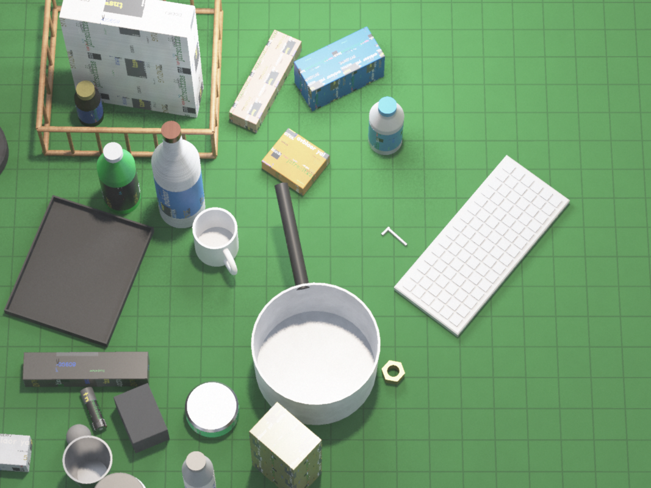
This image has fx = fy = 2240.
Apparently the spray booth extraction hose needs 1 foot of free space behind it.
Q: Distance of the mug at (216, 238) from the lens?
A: Around 12 feet
